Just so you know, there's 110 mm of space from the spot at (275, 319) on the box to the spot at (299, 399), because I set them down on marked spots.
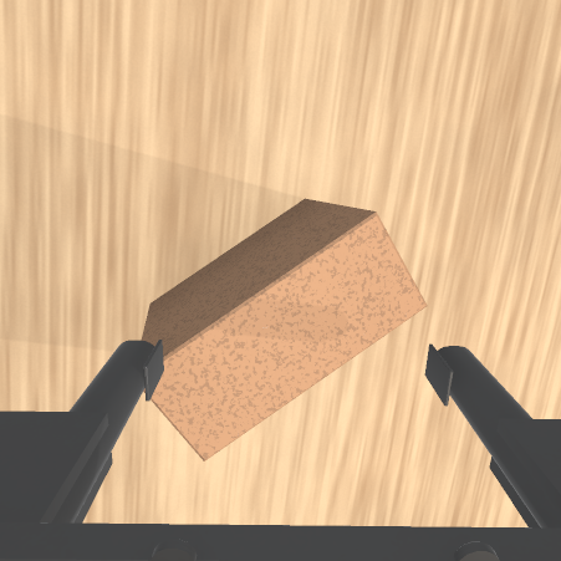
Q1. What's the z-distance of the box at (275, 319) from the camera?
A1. That's 130 mm.

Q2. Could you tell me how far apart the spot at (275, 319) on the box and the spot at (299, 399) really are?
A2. From what you told me, 110 mm.

